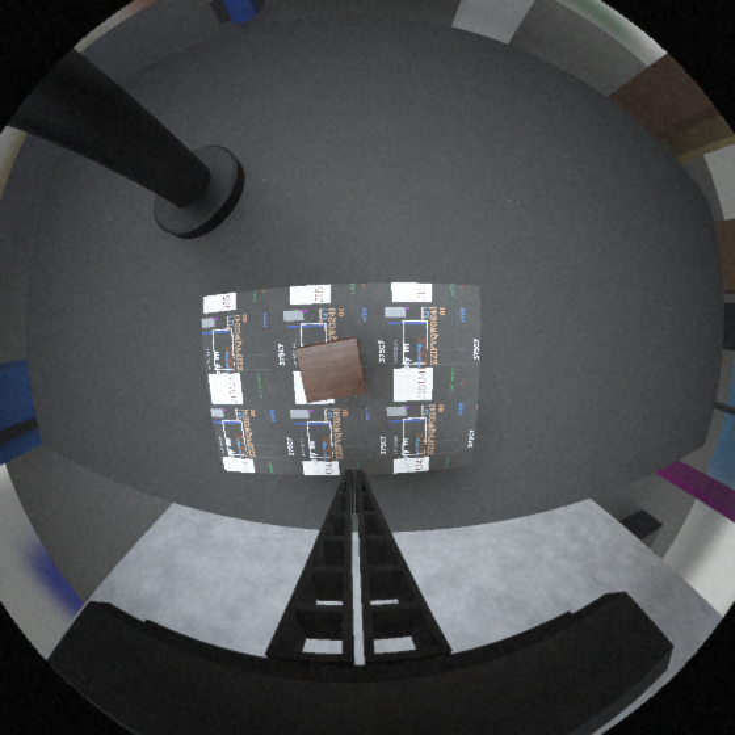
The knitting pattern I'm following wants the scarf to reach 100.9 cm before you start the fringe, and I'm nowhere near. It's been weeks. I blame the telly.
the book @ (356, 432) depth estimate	19.1 cm
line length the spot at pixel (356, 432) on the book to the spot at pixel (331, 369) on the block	5.5 cm
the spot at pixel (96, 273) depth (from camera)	18 cm
